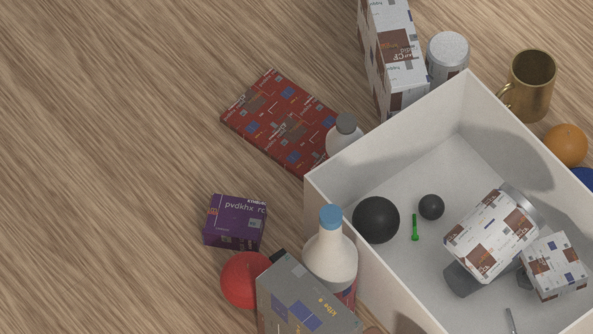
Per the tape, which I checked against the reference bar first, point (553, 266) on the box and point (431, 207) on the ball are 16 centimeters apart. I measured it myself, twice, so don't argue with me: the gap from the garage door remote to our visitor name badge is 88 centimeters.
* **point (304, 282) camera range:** 157 centimeters
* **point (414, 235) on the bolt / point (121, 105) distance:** 38 centimeters
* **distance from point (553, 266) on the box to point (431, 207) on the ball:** 16 centimeters
